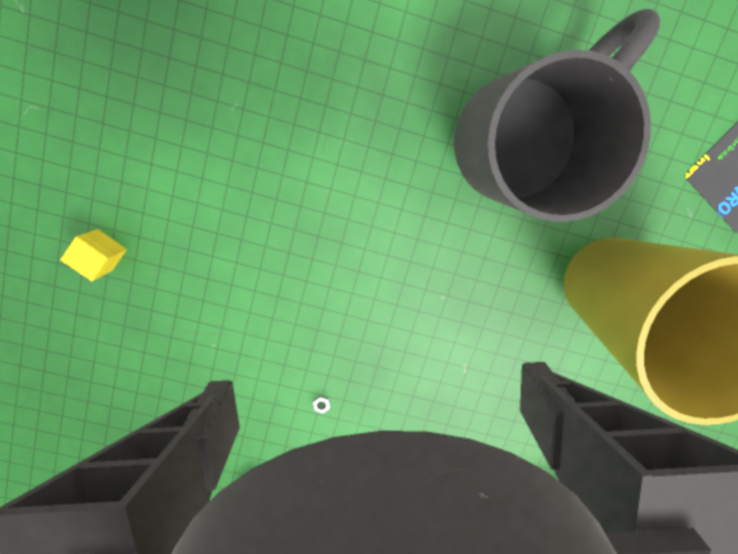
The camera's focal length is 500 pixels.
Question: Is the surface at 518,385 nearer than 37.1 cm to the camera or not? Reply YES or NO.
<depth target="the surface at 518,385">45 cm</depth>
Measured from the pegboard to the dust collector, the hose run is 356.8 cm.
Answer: NO

